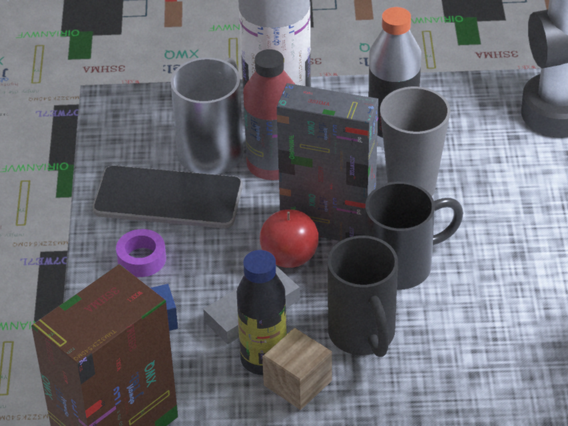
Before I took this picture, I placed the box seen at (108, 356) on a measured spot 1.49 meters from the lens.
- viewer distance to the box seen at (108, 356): 1.49 meters.
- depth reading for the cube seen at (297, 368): 1.61 meters.
